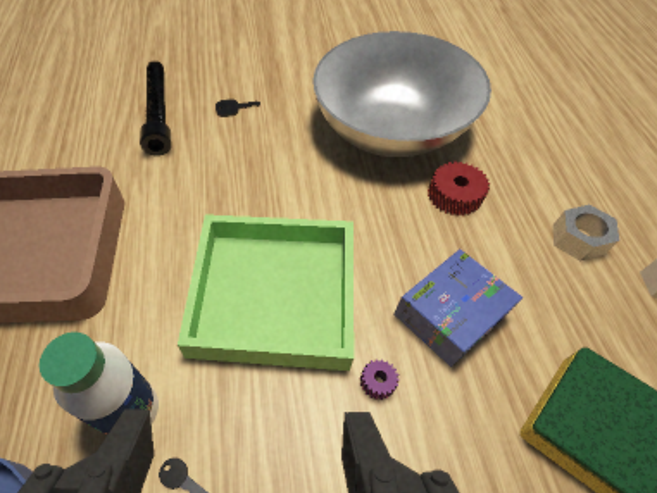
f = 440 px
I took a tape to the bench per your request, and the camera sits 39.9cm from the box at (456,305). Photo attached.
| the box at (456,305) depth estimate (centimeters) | 39.9 |
